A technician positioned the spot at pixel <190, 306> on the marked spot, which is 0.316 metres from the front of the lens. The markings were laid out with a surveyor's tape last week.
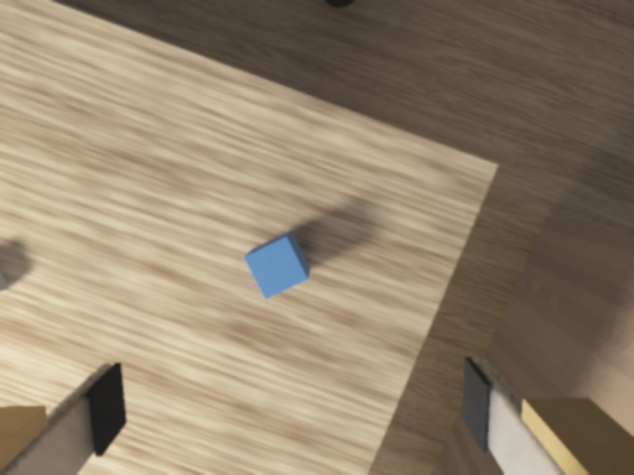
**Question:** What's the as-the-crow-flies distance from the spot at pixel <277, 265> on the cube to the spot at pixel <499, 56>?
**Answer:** 0.617 metres

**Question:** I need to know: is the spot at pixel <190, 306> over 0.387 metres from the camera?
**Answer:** no

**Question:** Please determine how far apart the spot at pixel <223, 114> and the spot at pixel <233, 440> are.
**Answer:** I get 0.238 metres.

